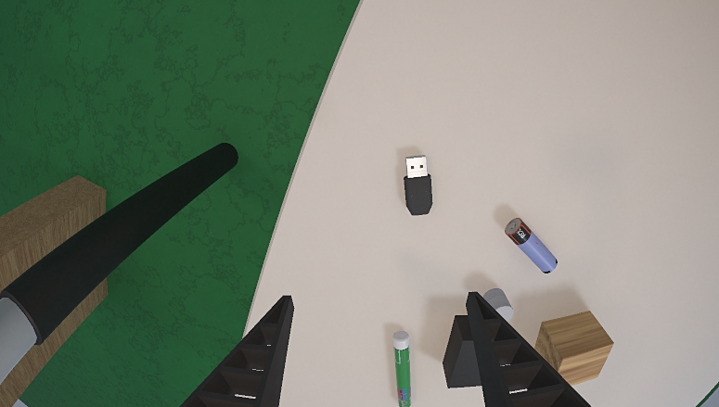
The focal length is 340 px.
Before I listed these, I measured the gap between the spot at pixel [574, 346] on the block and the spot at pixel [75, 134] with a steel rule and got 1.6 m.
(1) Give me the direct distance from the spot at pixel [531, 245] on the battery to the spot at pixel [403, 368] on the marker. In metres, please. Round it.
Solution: 0.14
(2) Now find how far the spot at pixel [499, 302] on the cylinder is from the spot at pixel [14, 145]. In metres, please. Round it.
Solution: 2.01
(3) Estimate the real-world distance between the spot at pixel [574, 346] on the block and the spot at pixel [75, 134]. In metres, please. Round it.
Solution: 1.6
